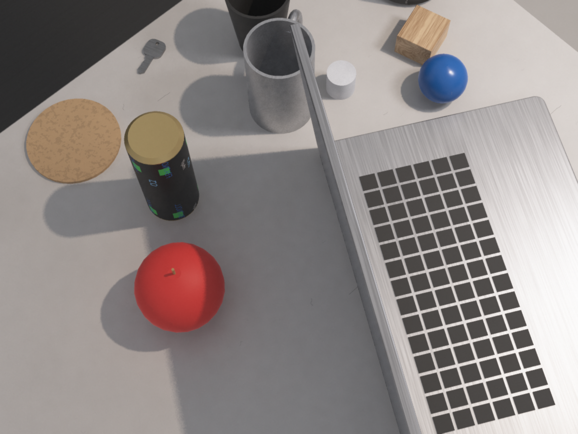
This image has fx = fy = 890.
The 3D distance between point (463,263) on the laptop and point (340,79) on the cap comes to 0.228 m.
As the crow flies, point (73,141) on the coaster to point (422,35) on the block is 0.382 m.
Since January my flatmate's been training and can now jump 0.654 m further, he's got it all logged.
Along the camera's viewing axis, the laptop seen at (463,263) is 0.863 m out.
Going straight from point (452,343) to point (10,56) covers 0.855 m.
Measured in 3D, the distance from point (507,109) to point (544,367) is 0.272 m.
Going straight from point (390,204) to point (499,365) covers 0.187 m.
